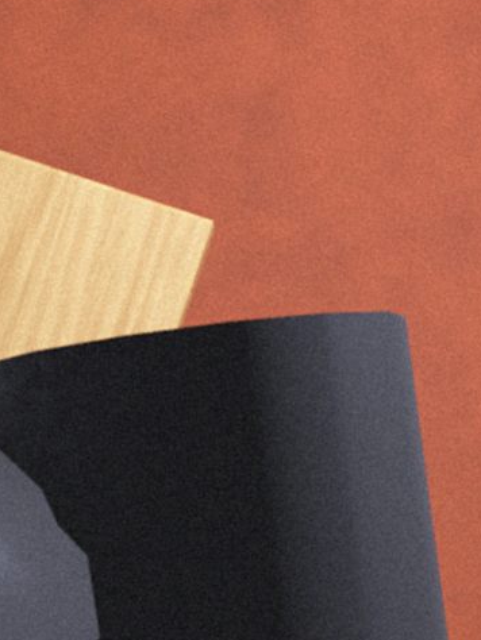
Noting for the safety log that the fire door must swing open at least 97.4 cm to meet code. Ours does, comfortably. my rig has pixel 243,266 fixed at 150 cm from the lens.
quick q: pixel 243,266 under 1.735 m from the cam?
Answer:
Yes.
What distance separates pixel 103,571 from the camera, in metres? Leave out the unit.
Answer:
0.263
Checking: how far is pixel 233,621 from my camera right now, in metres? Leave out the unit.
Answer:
0.259
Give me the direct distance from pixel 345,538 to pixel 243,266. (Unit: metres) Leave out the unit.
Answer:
1.237
